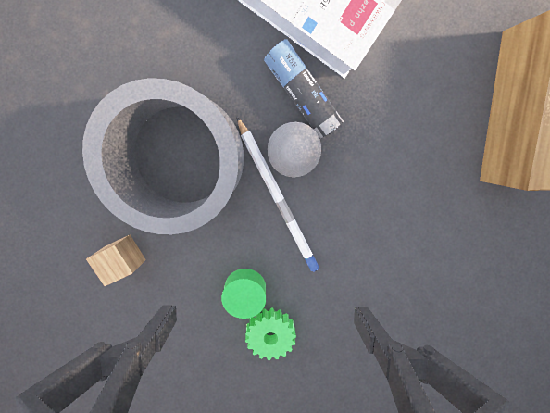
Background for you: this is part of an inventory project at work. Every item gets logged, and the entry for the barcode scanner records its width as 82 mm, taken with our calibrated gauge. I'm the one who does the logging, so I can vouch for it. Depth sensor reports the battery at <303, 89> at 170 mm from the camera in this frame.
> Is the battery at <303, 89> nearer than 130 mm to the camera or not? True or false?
False
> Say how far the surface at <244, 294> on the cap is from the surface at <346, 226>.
Measured point to point, the surface at <244, 294> on the cap and the surface at <346, 226> are 88 mm apart.
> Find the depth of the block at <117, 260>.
The range from the camera to the block at <117, 260> is 187 mm.
